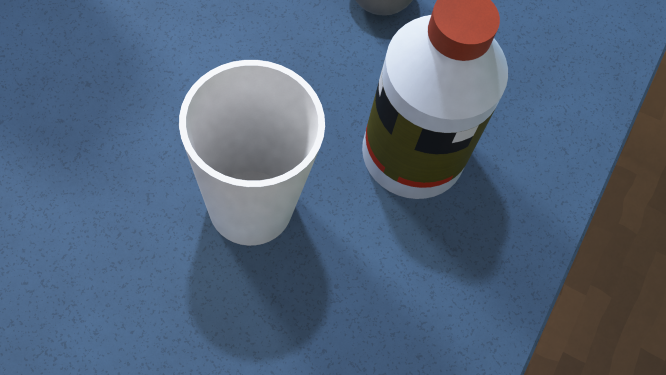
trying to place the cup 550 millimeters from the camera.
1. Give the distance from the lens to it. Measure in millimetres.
459 millimeters.
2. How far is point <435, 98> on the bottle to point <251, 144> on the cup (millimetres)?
109 millimeters.
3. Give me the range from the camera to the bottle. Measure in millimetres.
402 millimeters.
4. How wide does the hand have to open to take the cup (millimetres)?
62 millimeters.
